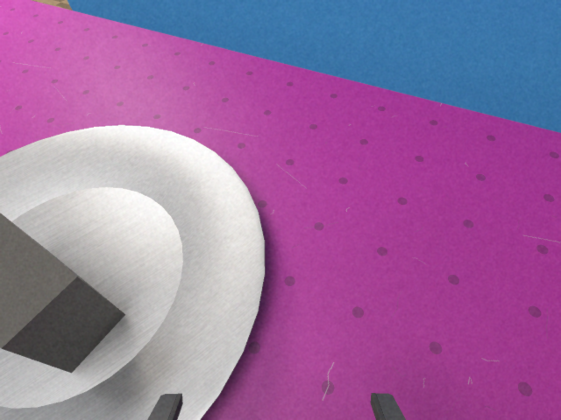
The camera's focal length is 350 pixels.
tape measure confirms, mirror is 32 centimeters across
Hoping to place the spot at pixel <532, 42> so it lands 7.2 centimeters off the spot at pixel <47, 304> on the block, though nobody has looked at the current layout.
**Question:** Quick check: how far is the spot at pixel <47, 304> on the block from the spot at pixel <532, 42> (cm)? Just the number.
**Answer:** 44.8

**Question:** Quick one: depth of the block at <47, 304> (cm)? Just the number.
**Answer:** 15.7

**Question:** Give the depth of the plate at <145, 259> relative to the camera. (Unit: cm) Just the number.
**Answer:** 22.9

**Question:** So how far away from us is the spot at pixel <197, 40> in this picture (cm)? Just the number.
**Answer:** 54.8

